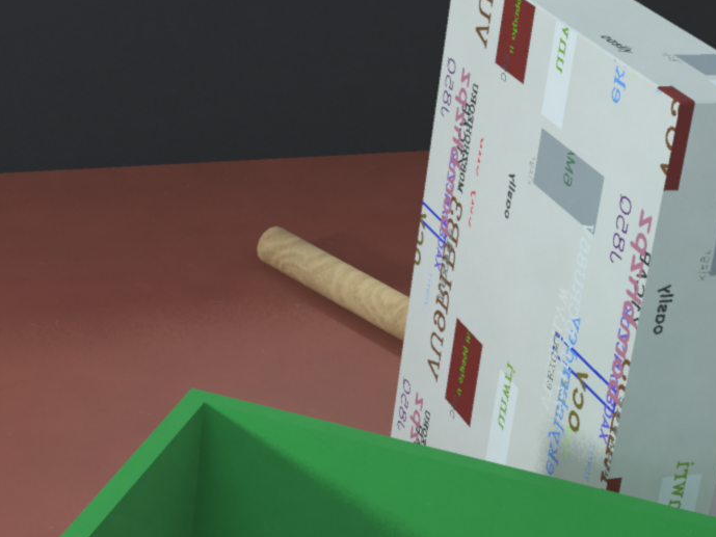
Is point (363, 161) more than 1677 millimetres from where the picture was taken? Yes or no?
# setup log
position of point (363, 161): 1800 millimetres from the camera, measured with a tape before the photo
yes
